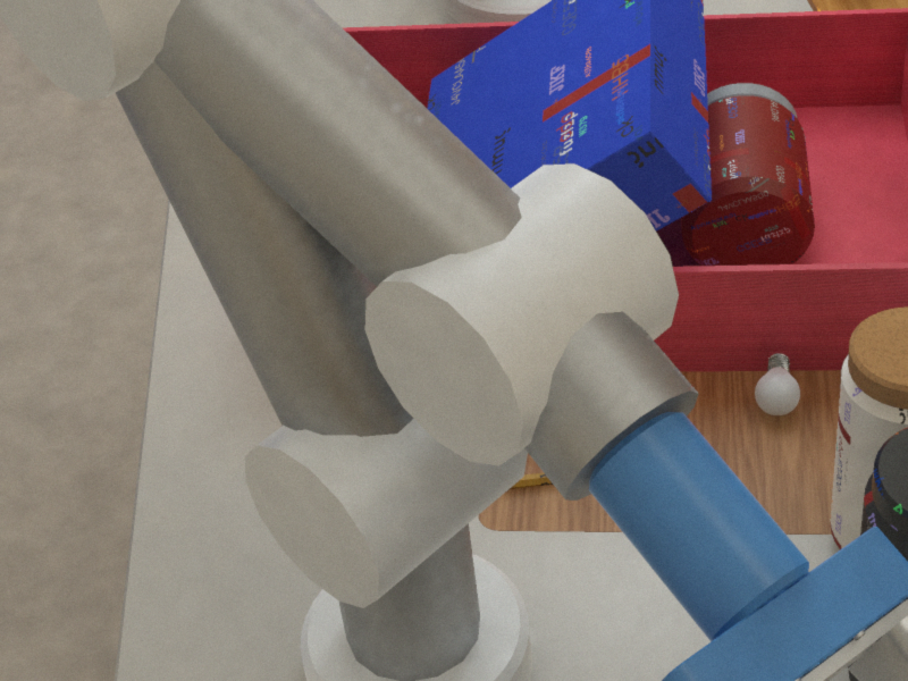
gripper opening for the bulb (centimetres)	2.3
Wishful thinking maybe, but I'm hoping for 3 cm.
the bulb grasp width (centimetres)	2.3
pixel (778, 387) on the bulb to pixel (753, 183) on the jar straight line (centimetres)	12.5
